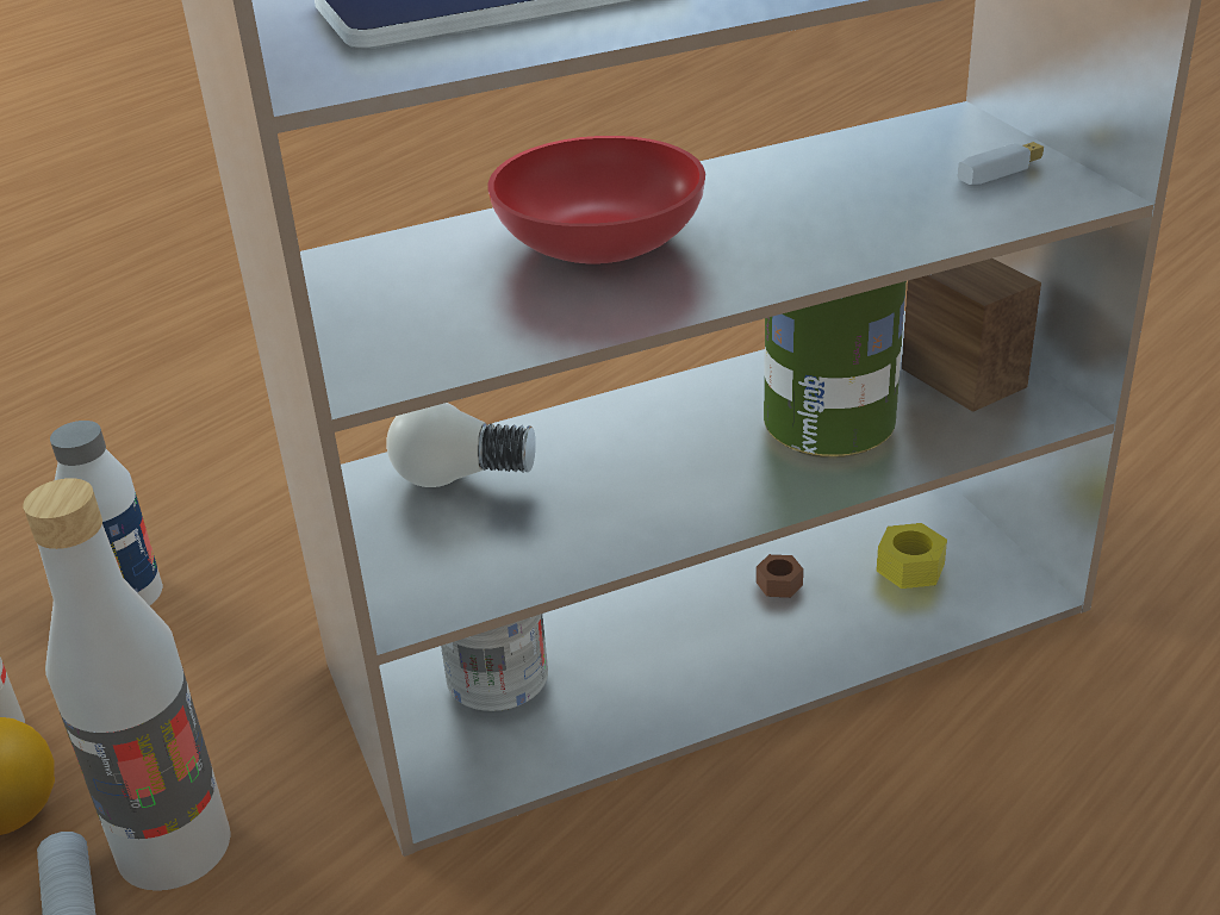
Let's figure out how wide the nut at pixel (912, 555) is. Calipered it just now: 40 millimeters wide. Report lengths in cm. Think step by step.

Physical size = 4.0 cm (from the question)
Answer: 4.0 cm
